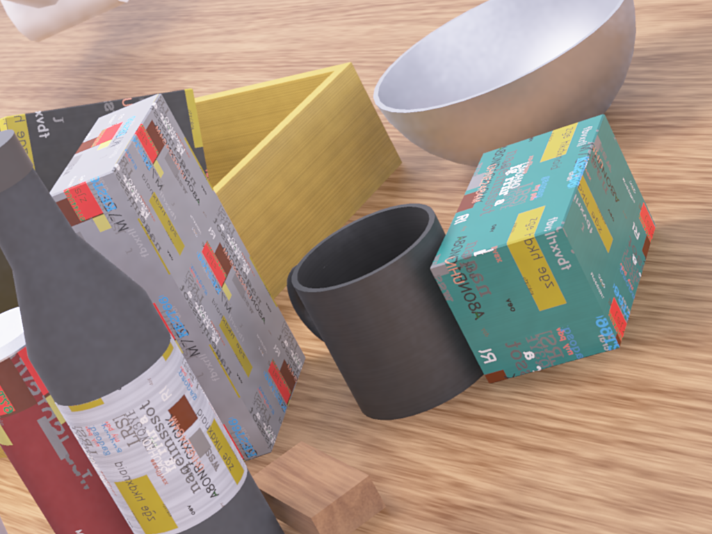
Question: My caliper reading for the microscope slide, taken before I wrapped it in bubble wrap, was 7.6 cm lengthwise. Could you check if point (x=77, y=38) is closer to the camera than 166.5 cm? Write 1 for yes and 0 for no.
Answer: 0

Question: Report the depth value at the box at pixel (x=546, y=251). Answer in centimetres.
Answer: 100.3

